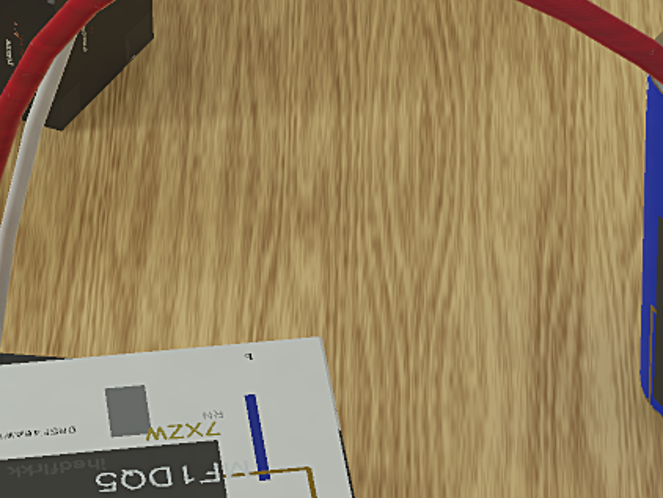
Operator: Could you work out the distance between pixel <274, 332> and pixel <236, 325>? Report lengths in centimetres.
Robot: 1.2 cm
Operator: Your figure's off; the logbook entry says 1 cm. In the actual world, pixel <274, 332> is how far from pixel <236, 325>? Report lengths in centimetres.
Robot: 1 cm
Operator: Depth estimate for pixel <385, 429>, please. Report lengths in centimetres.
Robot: 111.6 cm
